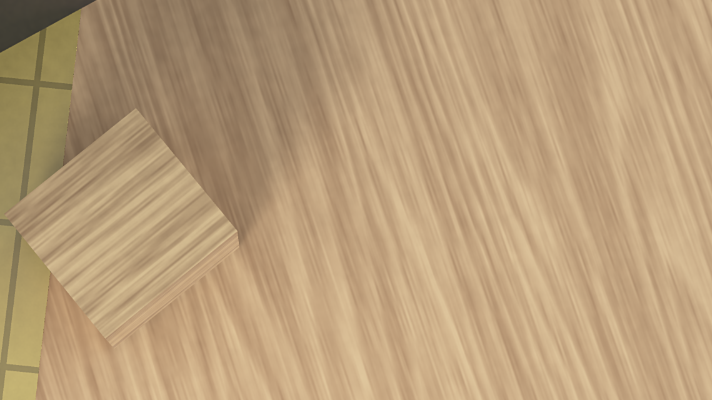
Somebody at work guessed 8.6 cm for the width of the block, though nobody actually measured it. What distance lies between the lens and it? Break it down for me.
Physical span ≈ 4.9 cm
Edge pixels: (58, 281), (190, 174)
Span in the image = sqrt((190 - 58)^2 + (281 - 174)^2) = 170 px
Focal length ≈ 2180 px
Distance from the camera = focal length * physical span / span in the image = 2180 * 4.9 / 170 = 62.8 cm
